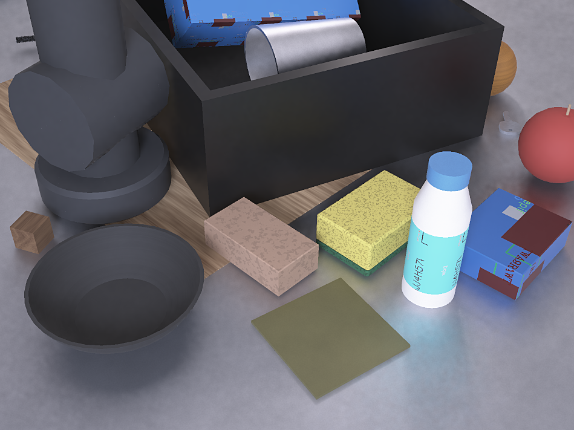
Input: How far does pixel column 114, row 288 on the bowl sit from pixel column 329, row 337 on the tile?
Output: 17.5 cm
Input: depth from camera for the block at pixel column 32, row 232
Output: 62.6 cm
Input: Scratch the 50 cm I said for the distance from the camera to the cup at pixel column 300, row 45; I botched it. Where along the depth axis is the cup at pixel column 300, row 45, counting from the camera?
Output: 77 cm
